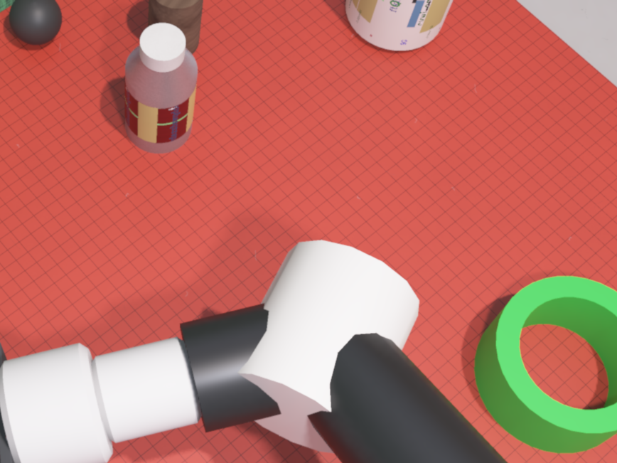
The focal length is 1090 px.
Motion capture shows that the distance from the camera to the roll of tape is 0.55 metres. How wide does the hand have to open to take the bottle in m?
0.039

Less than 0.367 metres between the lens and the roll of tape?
no

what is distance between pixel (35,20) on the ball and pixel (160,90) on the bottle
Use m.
0.107

